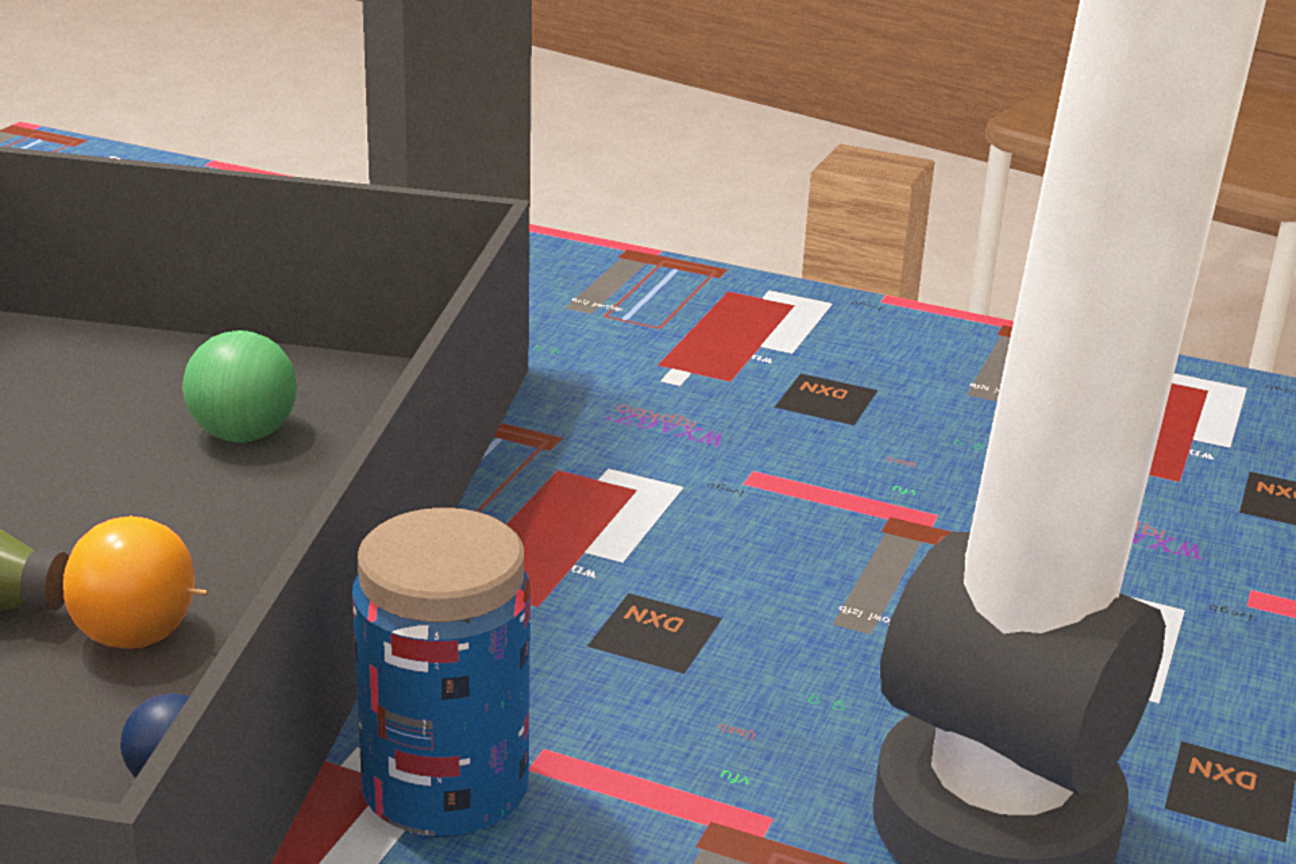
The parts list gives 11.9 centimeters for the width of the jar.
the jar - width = 11.9 centimeters.
